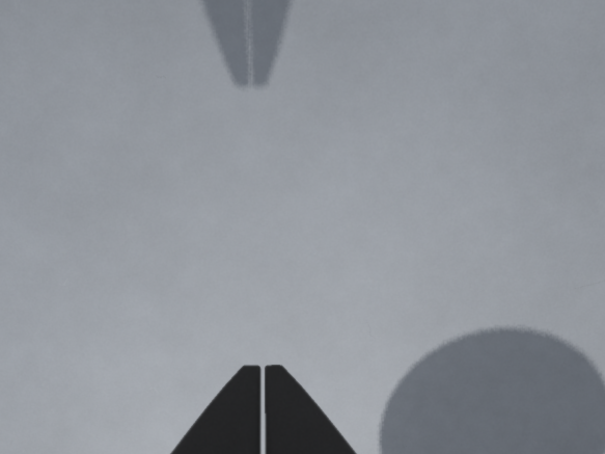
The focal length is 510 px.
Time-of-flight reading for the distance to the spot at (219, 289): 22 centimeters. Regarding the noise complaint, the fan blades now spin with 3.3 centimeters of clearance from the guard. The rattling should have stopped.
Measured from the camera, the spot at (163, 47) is 19 centimeters away.
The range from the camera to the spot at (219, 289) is 22 centimeters.
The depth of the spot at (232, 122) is 20 centimeters.
